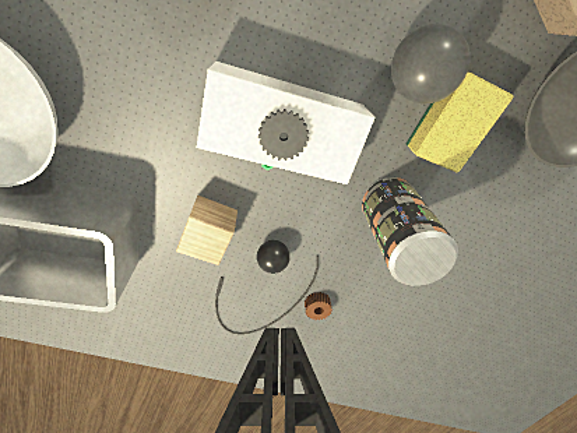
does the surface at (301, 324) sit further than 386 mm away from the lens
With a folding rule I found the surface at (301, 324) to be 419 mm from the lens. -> Yes.
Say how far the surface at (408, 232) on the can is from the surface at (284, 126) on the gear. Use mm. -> 117
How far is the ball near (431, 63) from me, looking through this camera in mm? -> 220
